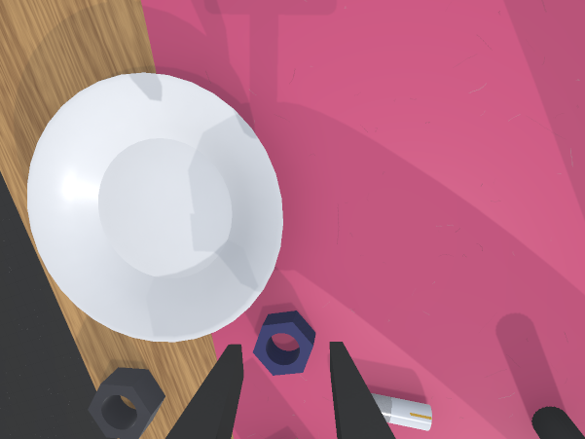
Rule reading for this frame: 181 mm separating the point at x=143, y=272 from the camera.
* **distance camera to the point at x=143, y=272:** 181 mm
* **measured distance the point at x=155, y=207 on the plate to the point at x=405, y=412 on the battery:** 138 mm
